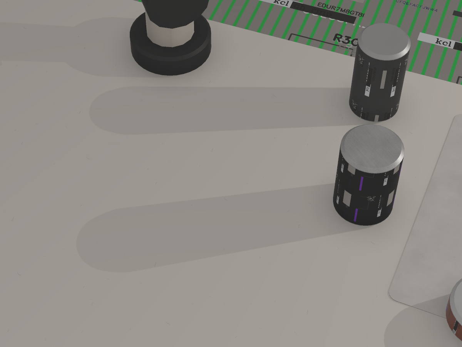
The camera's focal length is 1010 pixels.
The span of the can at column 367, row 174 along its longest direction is 0.126 m.
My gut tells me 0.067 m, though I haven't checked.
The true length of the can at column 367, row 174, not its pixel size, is 0.126 m.
